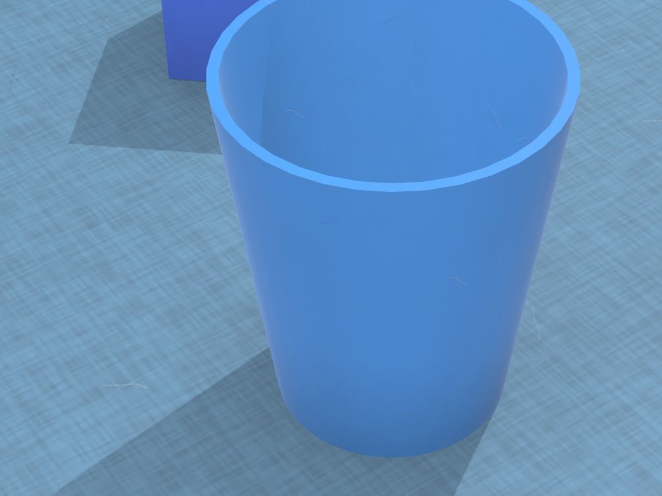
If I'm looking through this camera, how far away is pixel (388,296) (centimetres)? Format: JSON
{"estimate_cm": 43.6}
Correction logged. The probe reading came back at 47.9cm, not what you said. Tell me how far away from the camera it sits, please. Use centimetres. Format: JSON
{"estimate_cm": 47.9}
